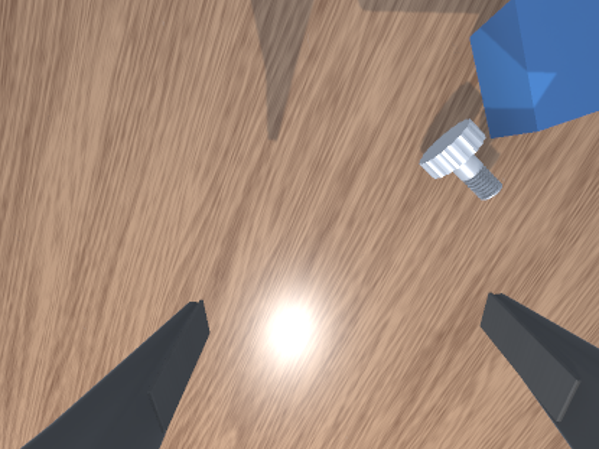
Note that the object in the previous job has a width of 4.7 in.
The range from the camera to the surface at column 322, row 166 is 6.2 in.
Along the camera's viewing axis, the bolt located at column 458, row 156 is 4.8 in out.
